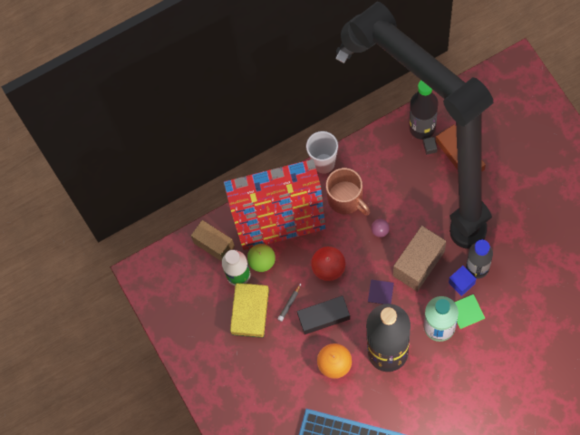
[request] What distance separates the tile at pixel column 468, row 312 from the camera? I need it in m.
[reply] Somewhere near 3.06 m.
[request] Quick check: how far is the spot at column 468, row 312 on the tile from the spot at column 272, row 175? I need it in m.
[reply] Close to 0.54 m.
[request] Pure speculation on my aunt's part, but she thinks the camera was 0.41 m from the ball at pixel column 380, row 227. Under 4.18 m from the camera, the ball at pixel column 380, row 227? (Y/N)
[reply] Y
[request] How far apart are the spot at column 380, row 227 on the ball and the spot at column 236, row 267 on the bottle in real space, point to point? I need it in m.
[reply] Roughly 0.33 m.
